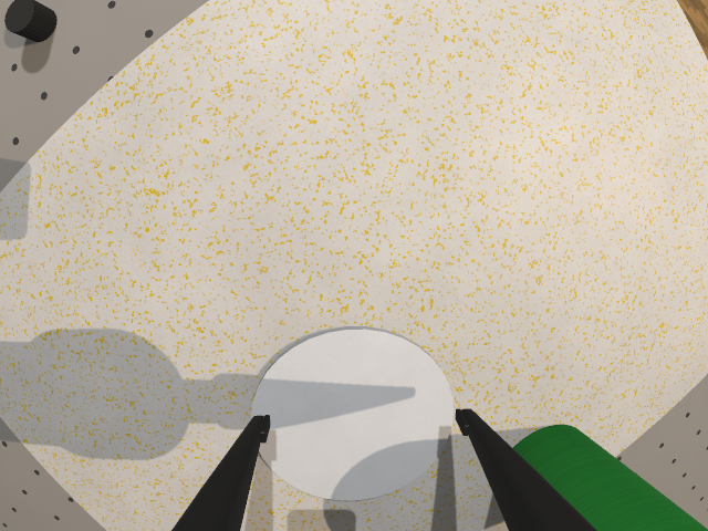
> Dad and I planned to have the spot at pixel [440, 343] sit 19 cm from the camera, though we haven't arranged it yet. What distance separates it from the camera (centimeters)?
20.3 cm.
